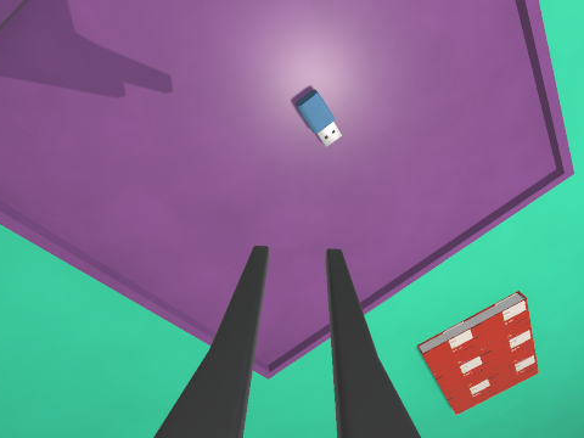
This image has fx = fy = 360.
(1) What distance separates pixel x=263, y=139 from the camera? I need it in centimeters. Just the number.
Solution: 21.5
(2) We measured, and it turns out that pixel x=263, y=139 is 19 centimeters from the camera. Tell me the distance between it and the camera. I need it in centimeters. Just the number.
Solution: 19
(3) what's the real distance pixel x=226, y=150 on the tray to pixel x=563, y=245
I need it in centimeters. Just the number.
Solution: 29.2
